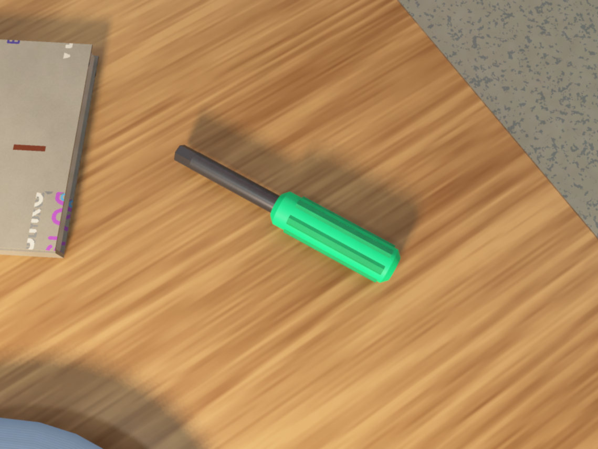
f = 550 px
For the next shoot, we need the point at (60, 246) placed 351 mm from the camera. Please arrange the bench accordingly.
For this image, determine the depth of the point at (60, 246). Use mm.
Around 281 mm.
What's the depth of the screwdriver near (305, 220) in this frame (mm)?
Around 270 mm.
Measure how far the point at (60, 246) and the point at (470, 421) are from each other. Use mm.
Around 222 mm.
